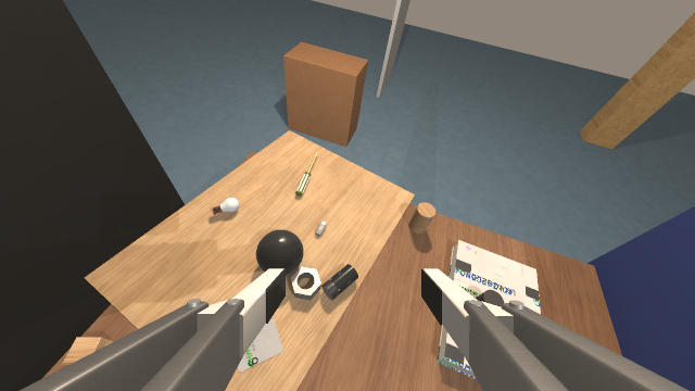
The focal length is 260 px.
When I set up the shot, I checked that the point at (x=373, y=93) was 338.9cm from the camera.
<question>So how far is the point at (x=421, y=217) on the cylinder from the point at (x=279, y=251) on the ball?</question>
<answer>About 31.2cm</answer>
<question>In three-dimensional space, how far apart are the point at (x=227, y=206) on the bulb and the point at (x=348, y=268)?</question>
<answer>About 29.8cm</answer>
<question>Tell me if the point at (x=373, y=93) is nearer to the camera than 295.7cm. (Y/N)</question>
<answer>N</answer>
